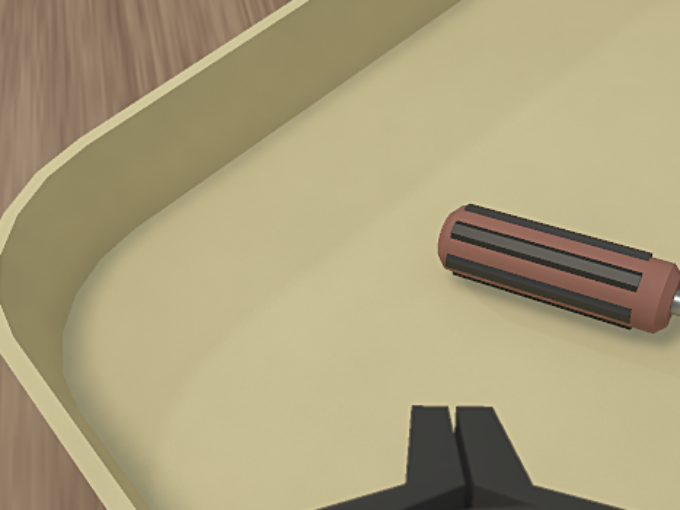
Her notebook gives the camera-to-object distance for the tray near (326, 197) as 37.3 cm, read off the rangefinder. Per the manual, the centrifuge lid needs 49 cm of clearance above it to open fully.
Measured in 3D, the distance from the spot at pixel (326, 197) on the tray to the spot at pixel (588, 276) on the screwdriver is 12.6 cm.
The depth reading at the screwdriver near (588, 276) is 29.2 cm.
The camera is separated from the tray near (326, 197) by 37.3 cm.
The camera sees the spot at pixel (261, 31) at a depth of 37 cm.
